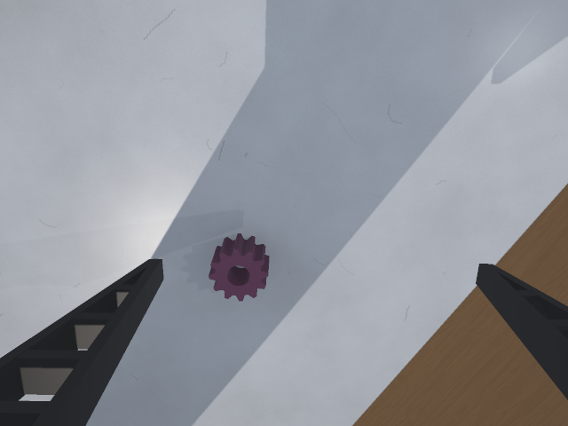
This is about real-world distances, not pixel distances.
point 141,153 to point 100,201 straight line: 3.9 centimeters.
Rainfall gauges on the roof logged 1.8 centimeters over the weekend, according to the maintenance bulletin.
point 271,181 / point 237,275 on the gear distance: 6 centimeters.
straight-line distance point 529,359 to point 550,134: 116.1 centimeters.
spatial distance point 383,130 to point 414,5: 6.3 centimeters.
